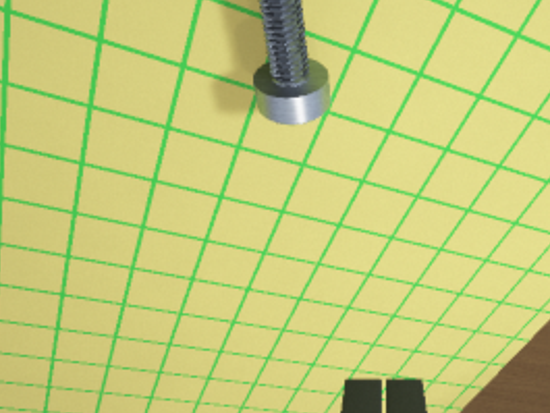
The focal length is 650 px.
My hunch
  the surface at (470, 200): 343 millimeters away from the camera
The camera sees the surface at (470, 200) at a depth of 253 millimeters.
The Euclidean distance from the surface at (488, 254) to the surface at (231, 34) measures 143 millimeters.
